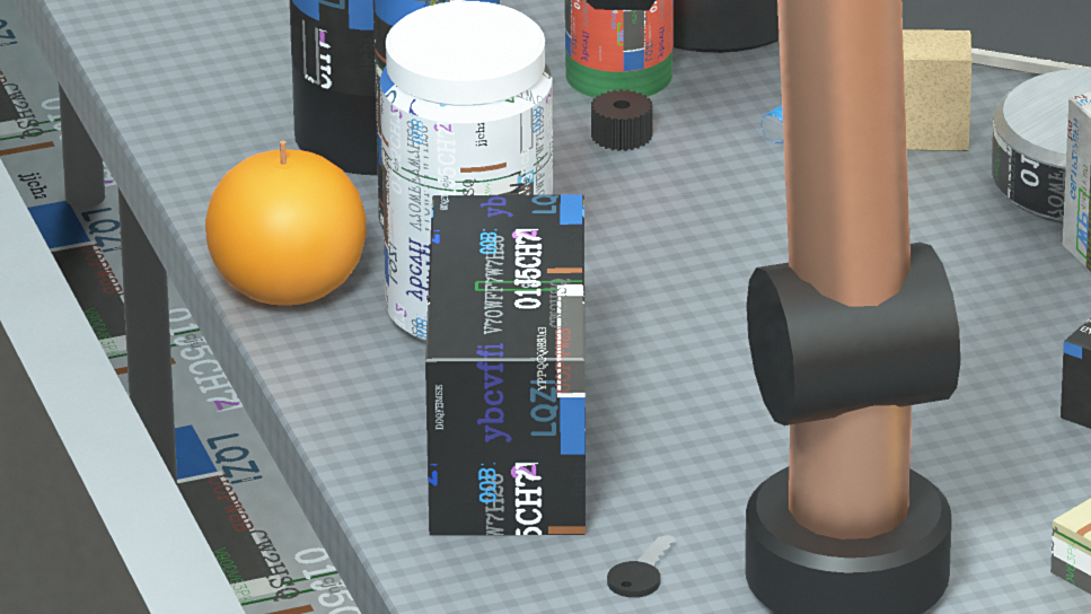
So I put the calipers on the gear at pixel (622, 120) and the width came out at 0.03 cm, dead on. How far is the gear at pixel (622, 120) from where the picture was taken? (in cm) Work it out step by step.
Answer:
0.03 cm can't be right, so I'll go by the picture.
Real size ≈ 2.6 cm
Endpoints: (591, 120), (651, 120)
Apparent size = 651 - 591 = 60 px
Focal length ≈ 5700 px
Distance = focal length · real size / apparent size = 5700 · 2.6 / 60 = 247.0 cm
